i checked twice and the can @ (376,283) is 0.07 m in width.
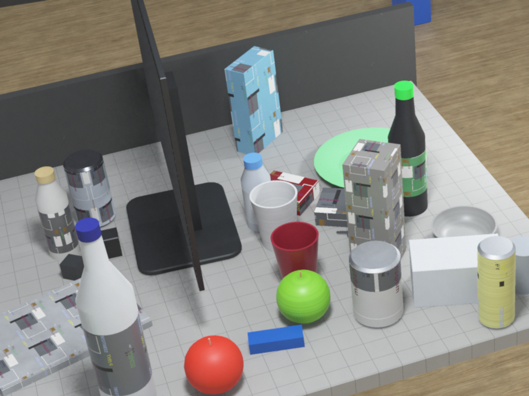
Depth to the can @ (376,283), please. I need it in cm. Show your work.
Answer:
True size: about 7.0 cm, as given
Edges: (350, 285), (401, 282)
Size in pixels = sqrt((401 - 350)^2 + (285 - 282)^2) = 51 px
Focal length: about 1170 px
Depth = focal length * true size / size in pixels = 1170 * 7.0 / 51 = 160.6 cm
